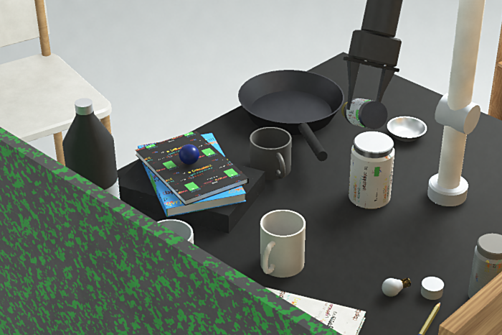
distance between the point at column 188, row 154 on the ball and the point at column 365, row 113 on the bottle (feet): 1.7
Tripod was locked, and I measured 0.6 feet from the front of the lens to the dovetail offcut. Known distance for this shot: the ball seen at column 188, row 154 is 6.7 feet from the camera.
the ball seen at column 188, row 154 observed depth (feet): 6.7
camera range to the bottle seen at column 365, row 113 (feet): 5.5
